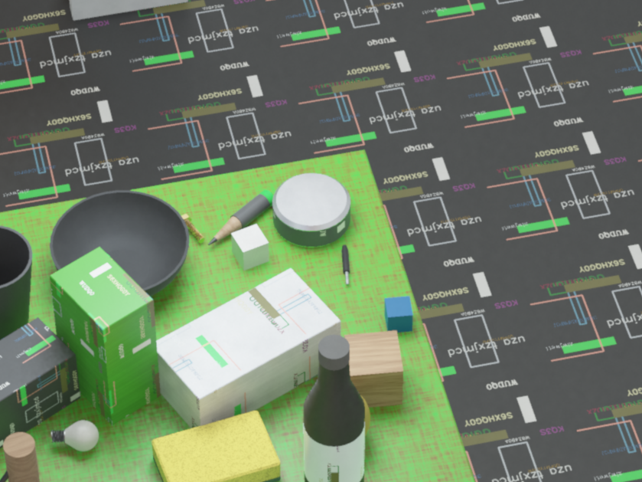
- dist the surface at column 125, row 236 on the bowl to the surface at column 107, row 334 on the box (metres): 0.3
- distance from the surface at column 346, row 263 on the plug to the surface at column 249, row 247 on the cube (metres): 0.1
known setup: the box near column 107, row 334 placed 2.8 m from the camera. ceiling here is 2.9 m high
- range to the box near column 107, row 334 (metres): 2.8
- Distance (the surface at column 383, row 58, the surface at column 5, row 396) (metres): 1.7
